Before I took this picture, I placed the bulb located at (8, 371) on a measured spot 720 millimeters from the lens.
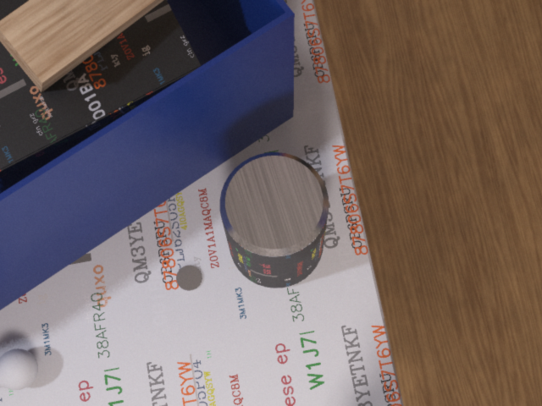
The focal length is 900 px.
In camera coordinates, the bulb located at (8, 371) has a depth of 720 millimeters.
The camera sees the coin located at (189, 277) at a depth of 771 millimeters.
